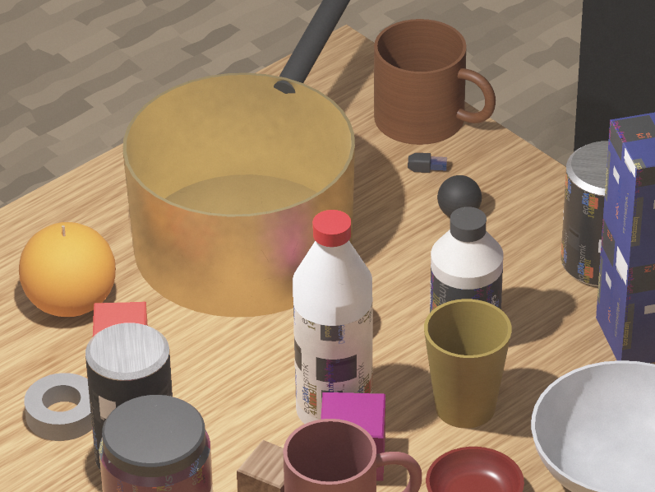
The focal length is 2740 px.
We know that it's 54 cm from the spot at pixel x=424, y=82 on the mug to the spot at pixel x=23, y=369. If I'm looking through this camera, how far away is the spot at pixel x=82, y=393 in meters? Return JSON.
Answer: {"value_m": 2.63}
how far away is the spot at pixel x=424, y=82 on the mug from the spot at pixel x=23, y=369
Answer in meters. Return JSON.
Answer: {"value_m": 0.54}
